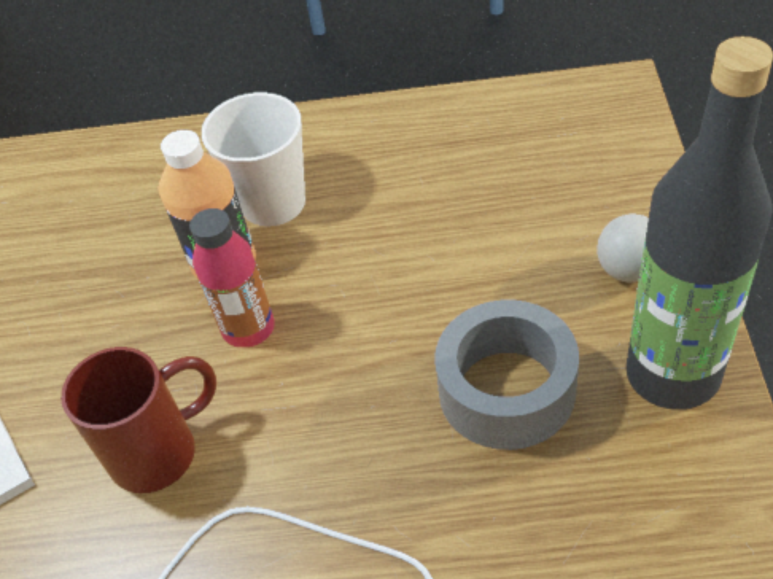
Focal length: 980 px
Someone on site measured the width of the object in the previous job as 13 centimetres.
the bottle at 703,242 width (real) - 7 centimetres
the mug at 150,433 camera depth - 71 centimetres
